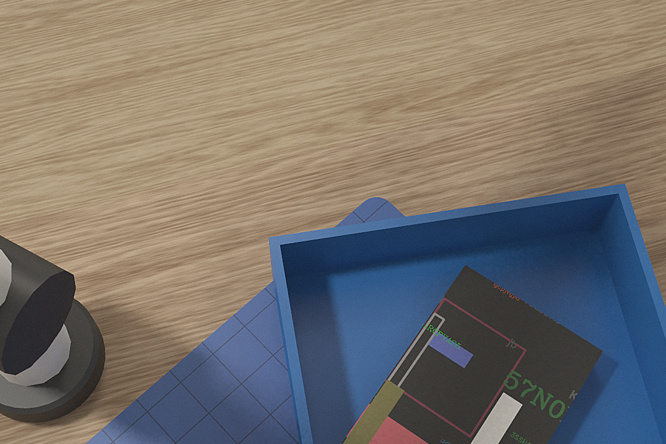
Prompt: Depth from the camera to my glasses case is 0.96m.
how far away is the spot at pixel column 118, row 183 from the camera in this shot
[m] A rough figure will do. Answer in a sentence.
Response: The depth of the spot at pixel column 118, row 183 is 1.81m.

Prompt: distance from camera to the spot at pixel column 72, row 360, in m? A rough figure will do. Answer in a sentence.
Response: In camera coordinates, the spot at pixel column 72, row 360 has a depth of 0.82m.

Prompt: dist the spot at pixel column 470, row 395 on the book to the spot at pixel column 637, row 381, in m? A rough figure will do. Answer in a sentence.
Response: As the crow flies, the spot at pixel column 470, row 395 on the book to the spot at pixel column 637, row 381 is 0.15m.

